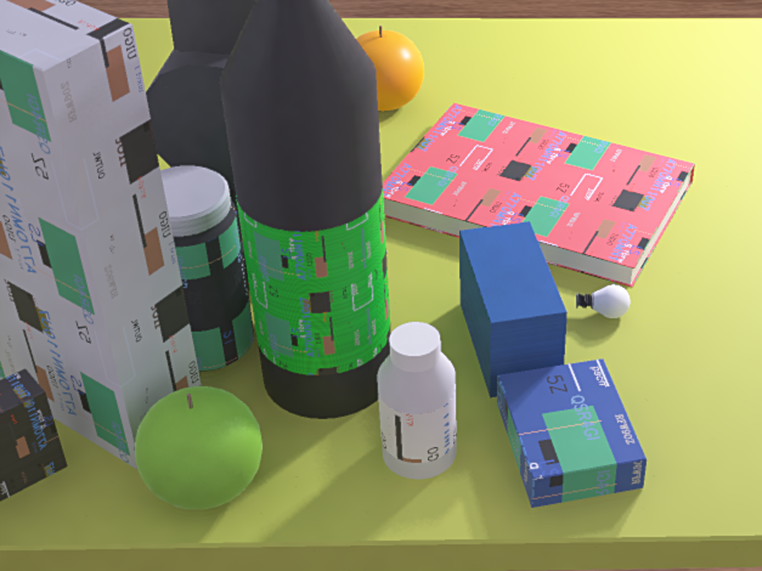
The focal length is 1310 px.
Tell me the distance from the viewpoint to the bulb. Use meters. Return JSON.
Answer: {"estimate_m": 0.924}
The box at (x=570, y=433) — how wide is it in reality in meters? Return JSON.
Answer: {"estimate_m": 0.076}
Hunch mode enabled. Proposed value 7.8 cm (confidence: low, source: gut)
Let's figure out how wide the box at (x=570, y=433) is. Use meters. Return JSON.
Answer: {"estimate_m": 0.076}
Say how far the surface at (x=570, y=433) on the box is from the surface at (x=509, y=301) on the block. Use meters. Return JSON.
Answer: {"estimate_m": 0.096}
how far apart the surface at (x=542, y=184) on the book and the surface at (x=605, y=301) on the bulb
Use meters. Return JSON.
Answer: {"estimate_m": 0.148}
